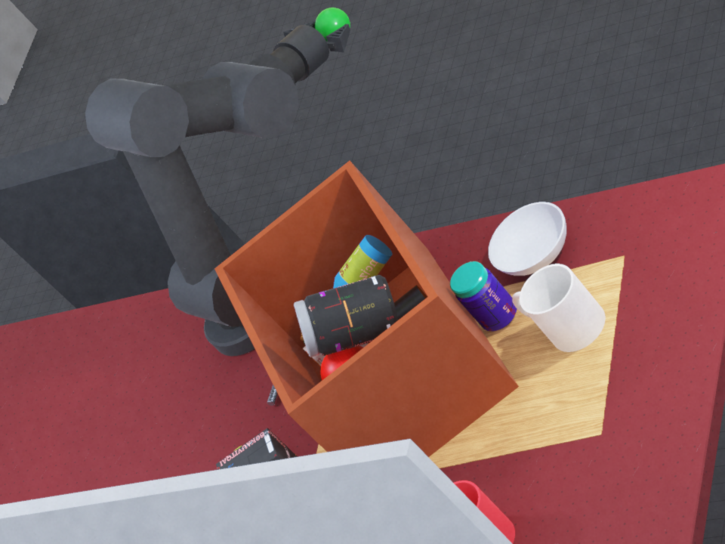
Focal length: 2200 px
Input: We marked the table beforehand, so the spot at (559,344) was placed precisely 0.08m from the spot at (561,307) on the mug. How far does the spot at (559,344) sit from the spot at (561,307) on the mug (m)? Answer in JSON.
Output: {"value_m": 0.08}
